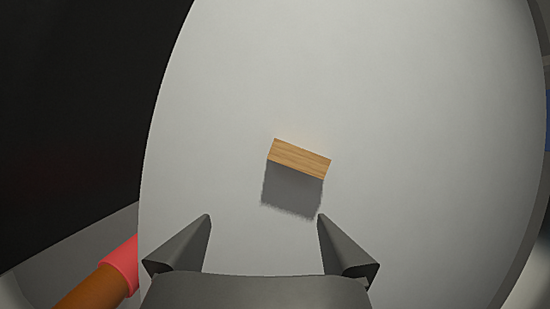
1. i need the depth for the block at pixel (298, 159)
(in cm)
23.8 cm
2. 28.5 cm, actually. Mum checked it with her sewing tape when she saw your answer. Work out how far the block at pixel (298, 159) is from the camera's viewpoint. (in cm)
28.5 cm
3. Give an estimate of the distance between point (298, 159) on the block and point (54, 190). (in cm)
67 cm
